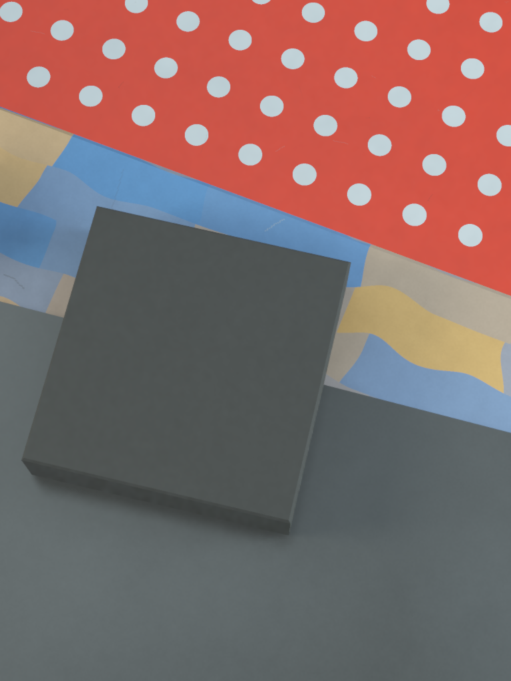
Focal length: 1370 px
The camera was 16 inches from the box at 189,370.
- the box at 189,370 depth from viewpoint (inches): 16
